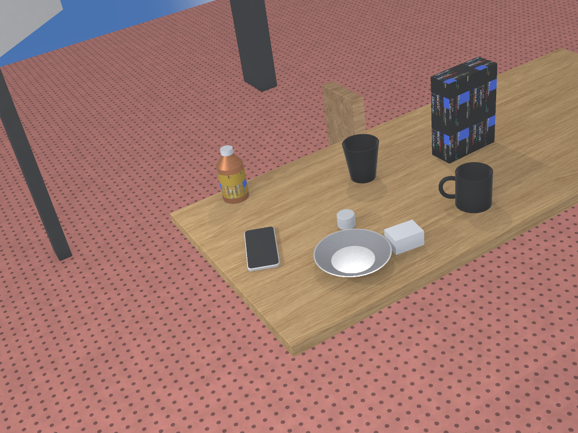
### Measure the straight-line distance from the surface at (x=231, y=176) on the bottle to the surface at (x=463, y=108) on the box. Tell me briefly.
Close to 0.58 m.

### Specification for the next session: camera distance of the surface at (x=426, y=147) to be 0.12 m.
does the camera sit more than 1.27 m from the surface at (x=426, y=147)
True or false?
true

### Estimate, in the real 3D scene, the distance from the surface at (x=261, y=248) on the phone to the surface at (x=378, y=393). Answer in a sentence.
It's about 1.04 m.

